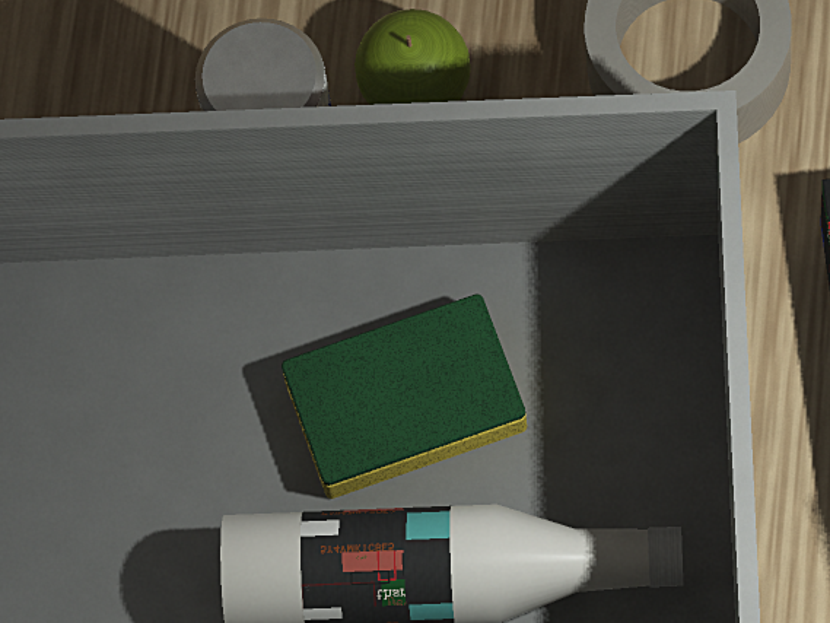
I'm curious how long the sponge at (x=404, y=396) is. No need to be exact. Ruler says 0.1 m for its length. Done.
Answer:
0.1 m
